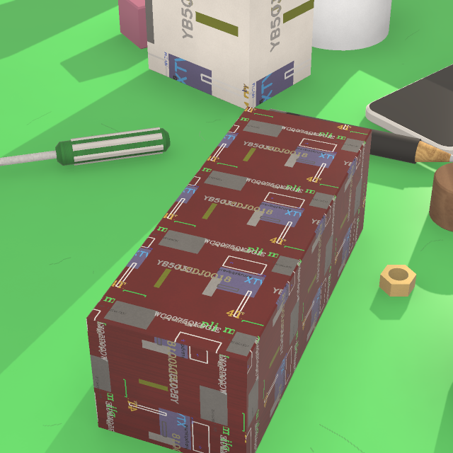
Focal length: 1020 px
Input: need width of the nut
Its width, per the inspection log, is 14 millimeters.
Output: 14 millimeters.
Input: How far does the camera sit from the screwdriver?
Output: About 486 millimeters.
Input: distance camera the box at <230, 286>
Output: About 335 millimeters.
